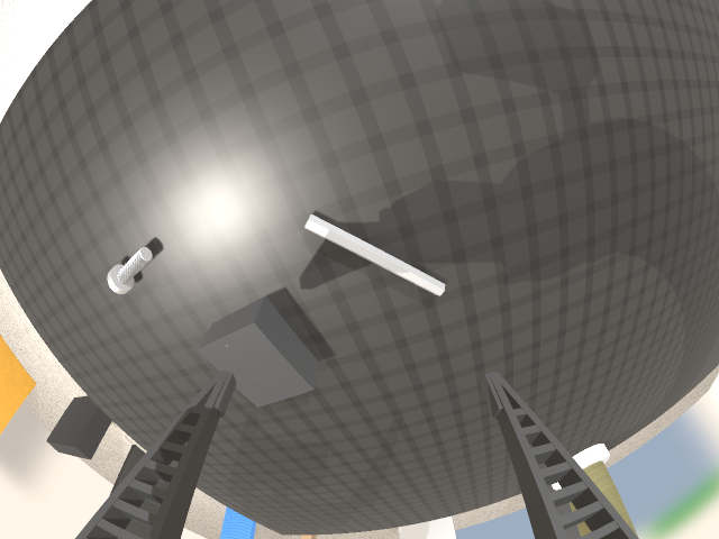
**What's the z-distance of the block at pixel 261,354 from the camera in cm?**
~12.8 cm.

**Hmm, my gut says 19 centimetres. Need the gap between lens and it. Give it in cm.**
~12.8 cm.

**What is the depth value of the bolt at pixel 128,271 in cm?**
~11.8 cm.

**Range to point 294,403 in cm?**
~17.6 cm.

